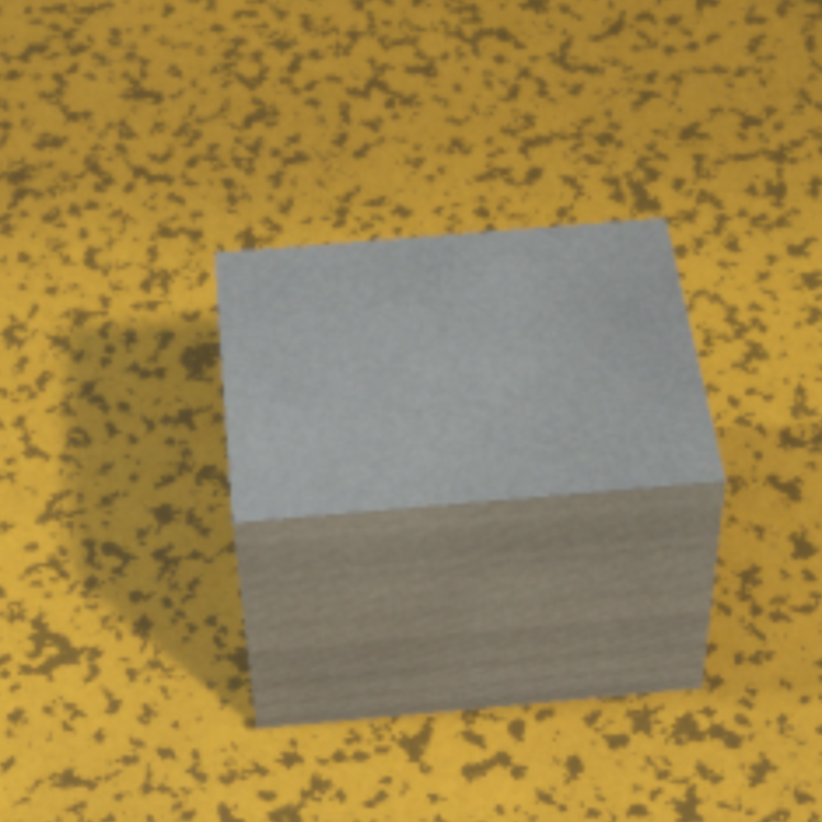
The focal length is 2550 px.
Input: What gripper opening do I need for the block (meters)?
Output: 0.045
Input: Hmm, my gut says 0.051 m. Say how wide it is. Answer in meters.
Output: 0.045
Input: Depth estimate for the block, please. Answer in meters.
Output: 0.233
